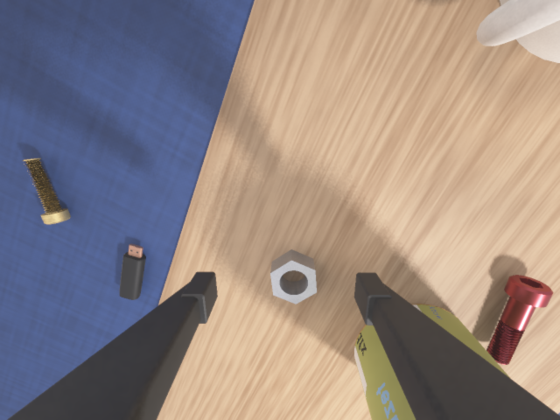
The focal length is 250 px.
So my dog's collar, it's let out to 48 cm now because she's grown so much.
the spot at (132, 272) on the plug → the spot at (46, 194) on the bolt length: 6.4 cm
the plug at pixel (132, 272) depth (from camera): 15.3 cm
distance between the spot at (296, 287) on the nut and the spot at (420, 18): 15 cm
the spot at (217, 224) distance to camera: 14.8 cm
